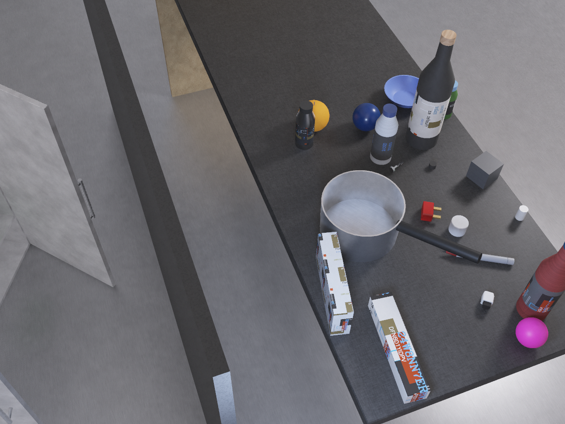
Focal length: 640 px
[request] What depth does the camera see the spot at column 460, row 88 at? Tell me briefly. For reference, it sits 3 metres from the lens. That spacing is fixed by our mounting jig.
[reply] It's 3 metres away.
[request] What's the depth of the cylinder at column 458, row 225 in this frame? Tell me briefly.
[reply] It's 1.52 metres away.
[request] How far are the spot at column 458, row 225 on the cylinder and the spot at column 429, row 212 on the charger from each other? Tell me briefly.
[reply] 0.08 metres
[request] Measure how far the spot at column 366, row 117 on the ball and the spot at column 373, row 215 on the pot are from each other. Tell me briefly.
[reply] I get 0.29 metres.
